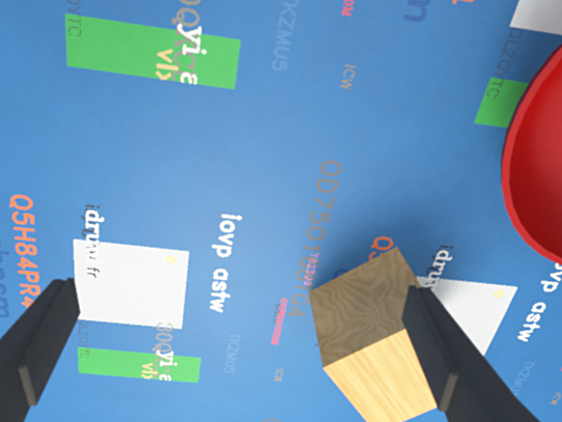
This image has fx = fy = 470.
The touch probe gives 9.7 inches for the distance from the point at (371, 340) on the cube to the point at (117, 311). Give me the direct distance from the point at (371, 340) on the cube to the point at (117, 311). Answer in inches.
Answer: 9.7 inches
